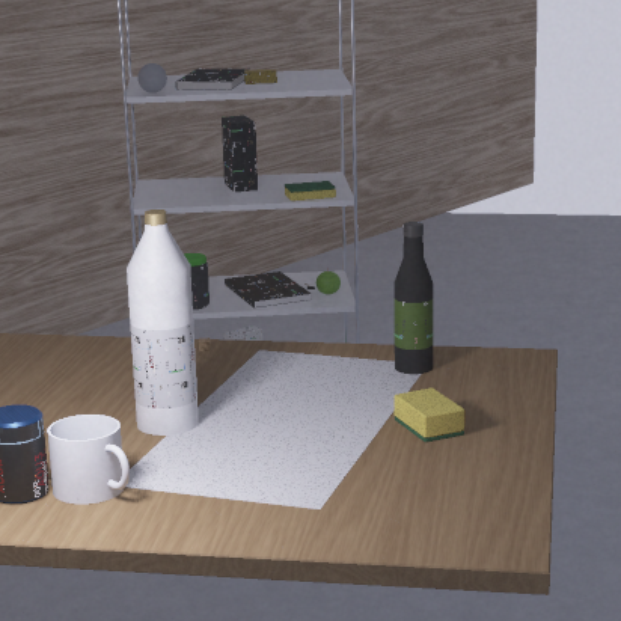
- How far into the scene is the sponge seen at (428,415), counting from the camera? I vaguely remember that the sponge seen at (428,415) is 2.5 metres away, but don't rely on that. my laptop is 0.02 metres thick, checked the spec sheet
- Measured from the camera, the sponge seen at (428,415) is 2.1 metres away.
